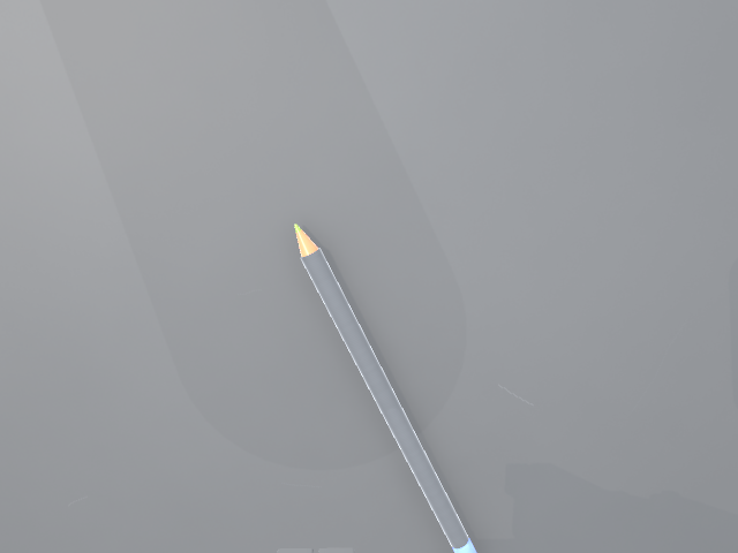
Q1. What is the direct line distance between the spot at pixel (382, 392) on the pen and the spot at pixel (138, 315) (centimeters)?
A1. 8.6

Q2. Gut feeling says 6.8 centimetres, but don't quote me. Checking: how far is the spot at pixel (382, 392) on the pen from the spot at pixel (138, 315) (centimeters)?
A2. 8.6

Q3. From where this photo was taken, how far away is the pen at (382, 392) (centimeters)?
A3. 19.9

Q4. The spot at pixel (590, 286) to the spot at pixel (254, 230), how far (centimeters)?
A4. 11.3

